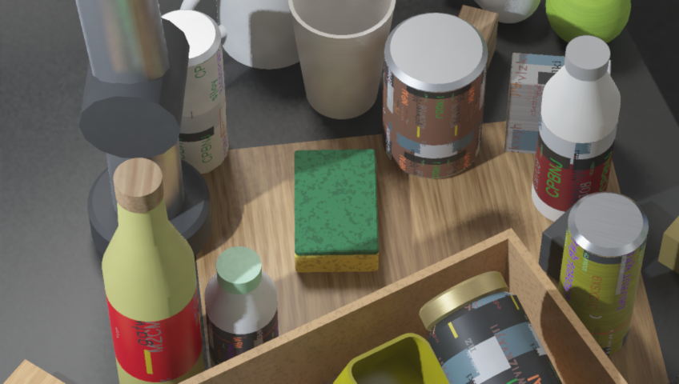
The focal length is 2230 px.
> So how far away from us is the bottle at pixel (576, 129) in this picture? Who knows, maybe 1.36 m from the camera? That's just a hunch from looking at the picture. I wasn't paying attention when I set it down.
1.54 m
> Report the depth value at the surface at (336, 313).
1.5 m
